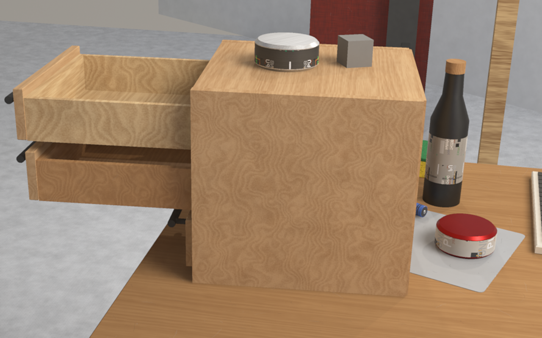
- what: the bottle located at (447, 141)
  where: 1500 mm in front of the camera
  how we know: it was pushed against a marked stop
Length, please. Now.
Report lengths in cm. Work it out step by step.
Distance from the camera ≈ 150.0 cm (your figure)
Edges: (439, 206), (456, 58)
Span in pixels = √((456 - 439)² + (206 - 58)²) = 149 px
Focal length ≈ 840 px
Physical span = distance from the camera · span in pixels / focal length = 150.0 · 149 / 840 = 26.6 cm
